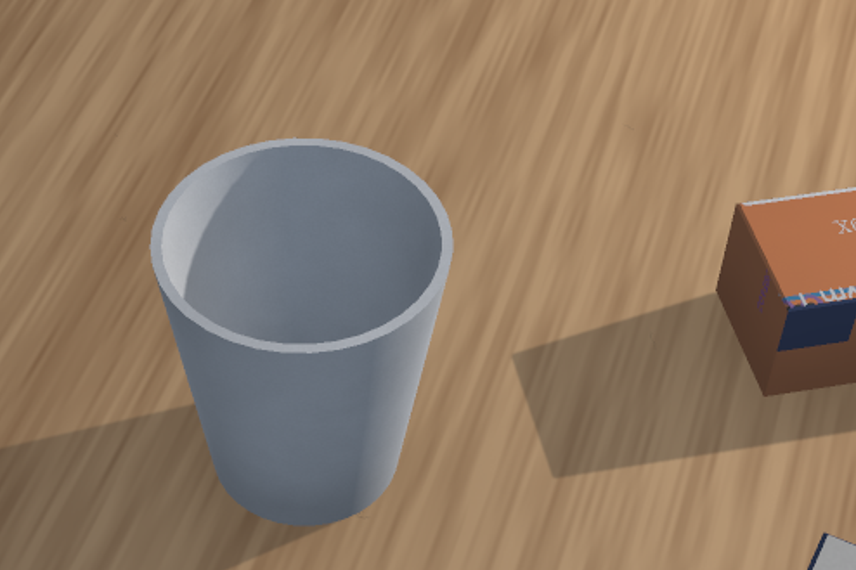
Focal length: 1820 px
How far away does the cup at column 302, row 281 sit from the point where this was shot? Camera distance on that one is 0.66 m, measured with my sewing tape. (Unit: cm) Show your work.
Distance from the camera = 66.0 cm, as given
No estimate is needed, so the answer is 66.0 cm.
